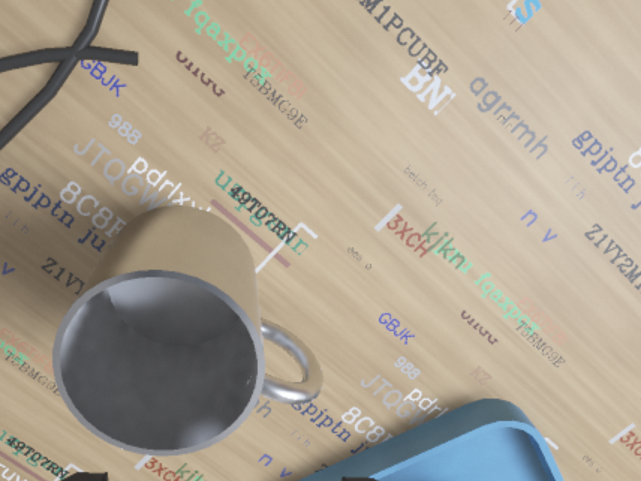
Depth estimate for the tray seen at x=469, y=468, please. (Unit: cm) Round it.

Its depth is about 38 cm.

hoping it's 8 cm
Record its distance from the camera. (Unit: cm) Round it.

38 cm, roughly.

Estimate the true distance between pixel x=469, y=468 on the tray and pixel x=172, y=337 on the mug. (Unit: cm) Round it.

~21 cm

